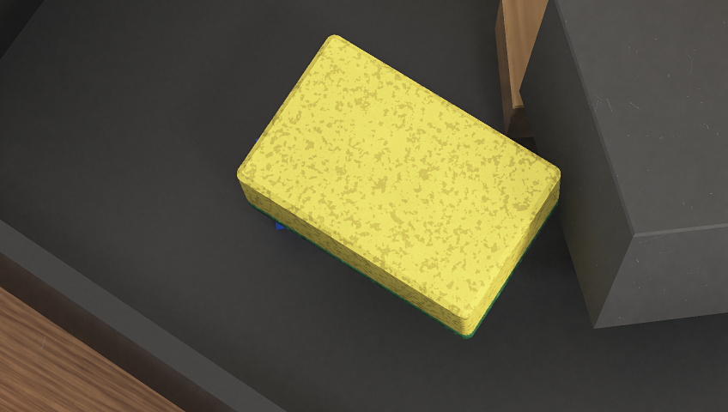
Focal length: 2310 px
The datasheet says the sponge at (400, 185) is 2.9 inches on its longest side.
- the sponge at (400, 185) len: 2.9 inches
